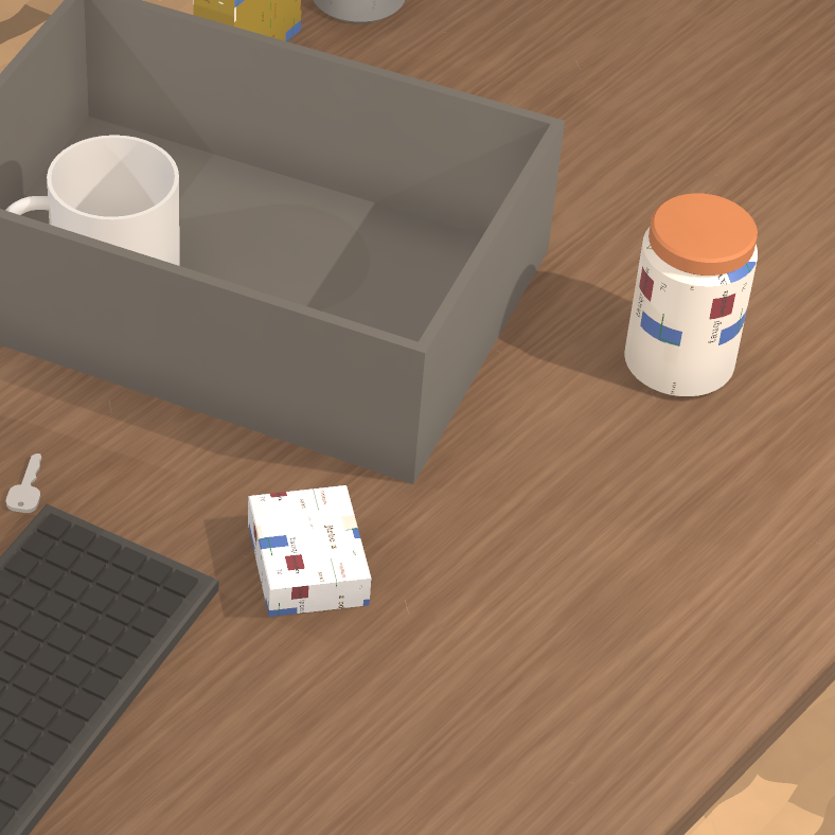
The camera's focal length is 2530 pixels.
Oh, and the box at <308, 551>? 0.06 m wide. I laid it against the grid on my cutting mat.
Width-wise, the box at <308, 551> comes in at 0.06 m.
